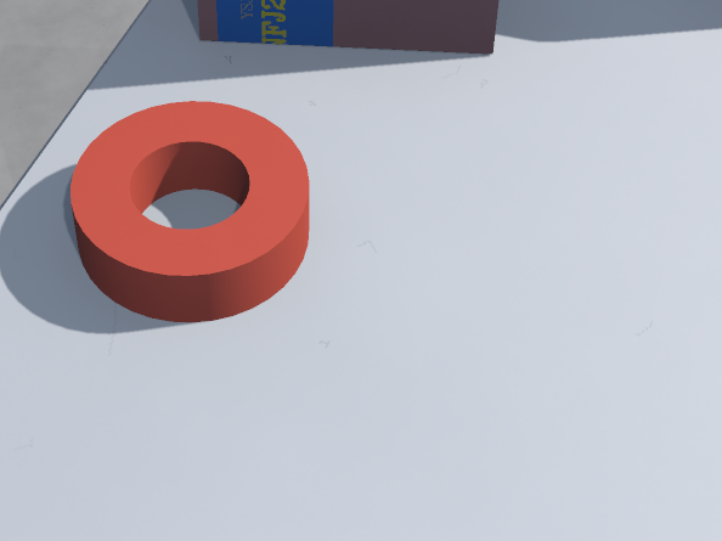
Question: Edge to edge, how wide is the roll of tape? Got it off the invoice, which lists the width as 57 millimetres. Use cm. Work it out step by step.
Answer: Actual span ≈ 5.7 cm (given)
There's nothing to calculate: the width is 5.7 cm.
